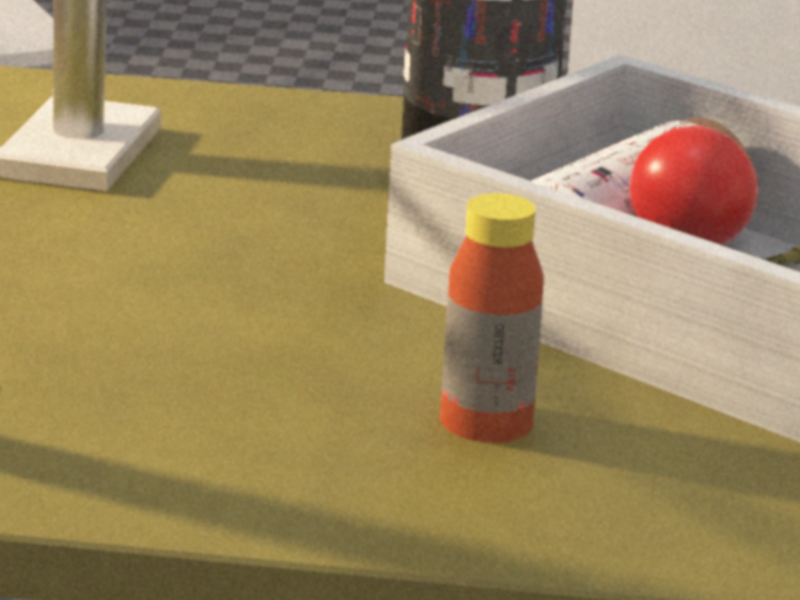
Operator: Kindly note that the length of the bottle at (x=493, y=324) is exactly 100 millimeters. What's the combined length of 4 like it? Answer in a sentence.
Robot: That comes to 400 millimeters.
